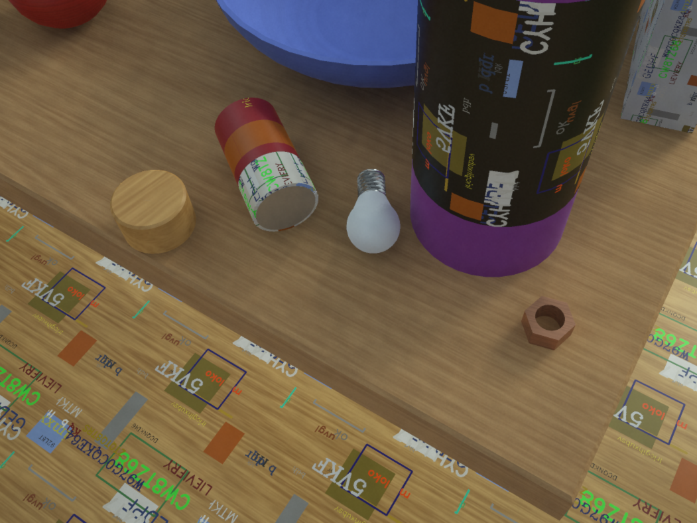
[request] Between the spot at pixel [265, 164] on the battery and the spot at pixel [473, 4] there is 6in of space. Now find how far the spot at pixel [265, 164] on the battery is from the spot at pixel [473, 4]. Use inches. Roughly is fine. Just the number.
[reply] 6
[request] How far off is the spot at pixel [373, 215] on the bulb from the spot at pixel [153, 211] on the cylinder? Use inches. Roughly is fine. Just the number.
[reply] 4
